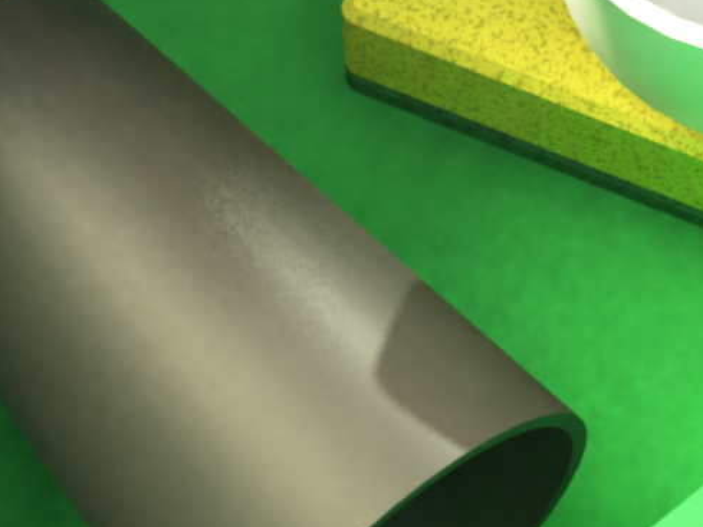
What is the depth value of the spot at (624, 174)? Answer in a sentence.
The range from the camera to the spot at (624, 174) is 75.6 centimeters.

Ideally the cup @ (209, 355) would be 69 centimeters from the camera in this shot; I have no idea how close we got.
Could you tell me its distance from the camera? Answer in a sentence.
The depth of the cup @ (209, 355) is 68 centimeters.

